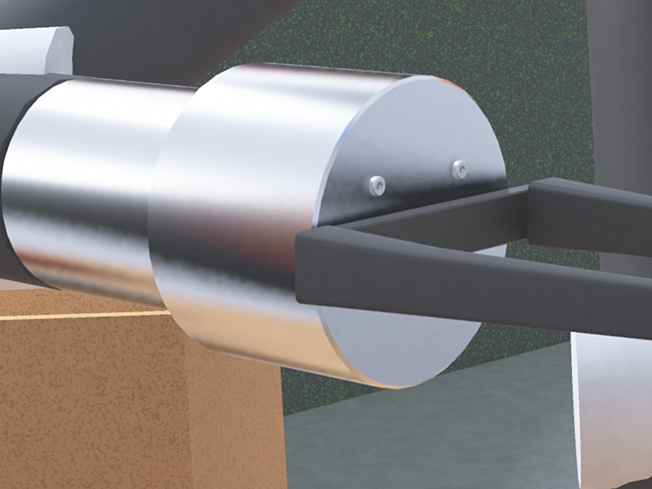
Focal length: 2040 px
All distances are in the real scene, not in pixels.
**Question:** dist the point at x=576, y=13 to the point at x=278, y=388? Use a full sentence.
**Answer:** The segment joining the point at x=576, y=13 and the point at x=278, y=388 has a length of 4.738 meters.

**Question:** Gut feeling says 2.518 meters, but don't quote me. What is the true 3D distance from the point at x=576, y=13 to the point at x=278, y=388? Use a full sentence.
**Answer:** A straight line from the point at x=576, y=13 to the point at x=278, y=388 would be 4.738 meters long.

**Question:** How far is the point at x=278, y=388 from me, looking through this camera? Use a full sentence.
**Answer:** The point at x=278, y=388 sits 1.256 meters from the camera.

